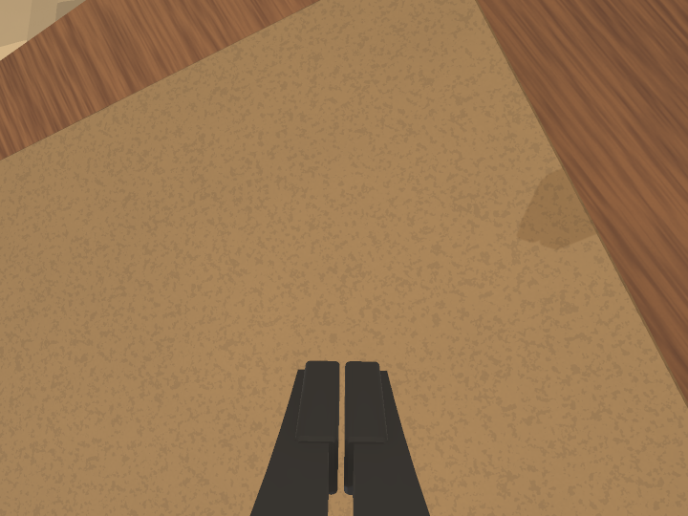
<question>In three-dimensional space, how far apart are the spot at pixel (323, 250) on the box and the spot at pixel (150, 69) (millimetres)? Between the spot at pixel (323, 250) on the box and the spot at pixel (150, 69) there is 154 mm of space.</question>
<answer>154</answer>
